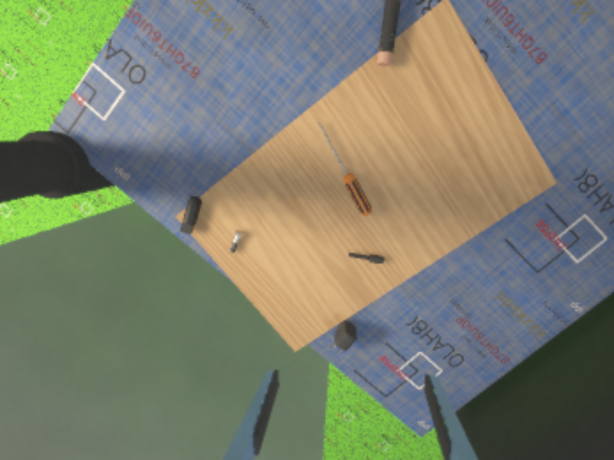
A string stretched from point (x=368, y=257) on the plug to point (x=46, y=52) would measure 1.245 m.
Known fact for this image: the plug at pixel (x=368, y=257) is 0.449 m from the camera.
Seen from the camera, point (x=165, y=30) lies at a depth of 0.41 m.
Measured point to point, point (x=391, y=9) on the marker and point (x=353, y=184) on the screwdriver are 0.202 m apart.
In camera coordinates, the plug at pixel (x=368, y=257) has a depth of 0.449 m.
